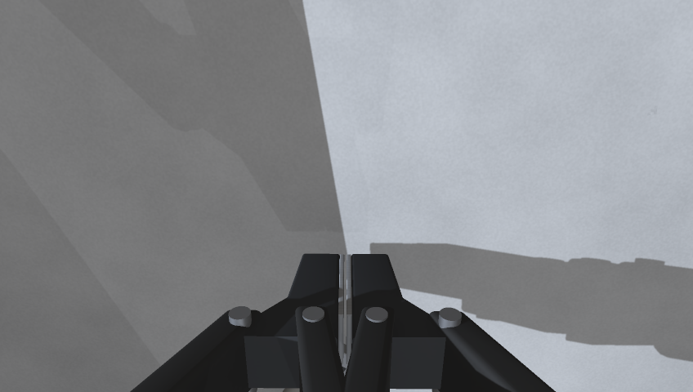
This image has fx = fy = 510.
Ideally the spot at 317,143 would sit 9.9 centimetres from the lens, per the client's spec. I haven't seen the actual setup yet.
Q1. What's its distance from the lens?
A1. 13.3 centimetres

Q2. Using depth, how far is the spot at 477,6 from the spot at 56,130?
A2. 10.9 centimetres

